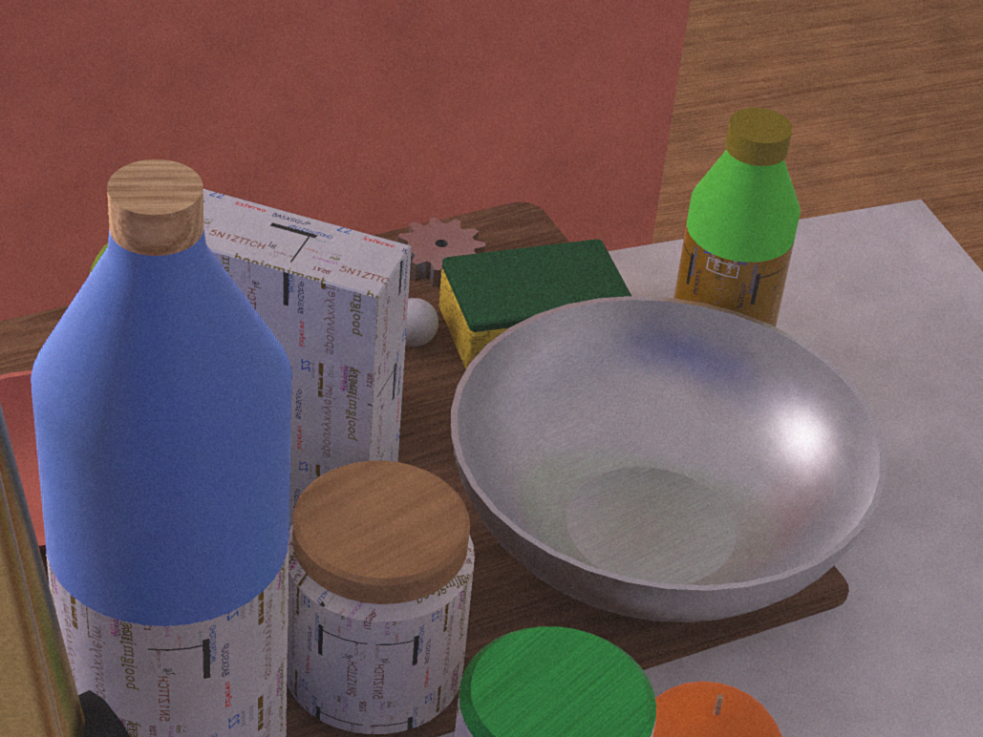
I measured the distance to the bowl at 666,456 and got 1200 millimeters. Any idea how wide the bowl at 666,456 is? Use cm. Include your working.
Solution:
Depth = 120.0 cm (as stated)
Endpoints: (453, 403), (871, 514)
Size in pixels = √((871 − 453)² + (514 − 403)²) = 432 px
Focal length ≈ 2110 px
Physical size = depth × size in pixels ÷ focal length = 120.0 × 432 ÷ 2110 = 24.6 cm
